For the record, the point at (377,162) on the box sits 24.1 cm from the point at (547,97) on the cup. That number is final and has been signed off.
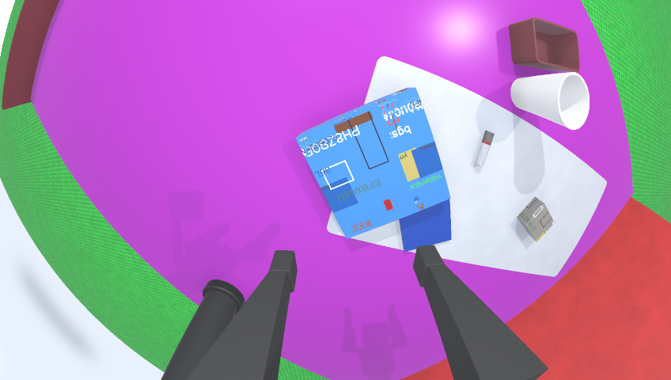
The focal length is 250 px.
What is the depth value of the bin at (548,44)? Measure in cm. 25.3
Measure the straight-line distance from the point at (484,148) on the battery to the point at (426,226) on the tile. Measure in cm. 15.3
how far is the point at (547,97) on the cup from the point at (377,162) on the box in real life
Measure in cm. 24.1
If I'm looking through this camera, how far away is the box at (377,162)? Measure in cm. 30.5
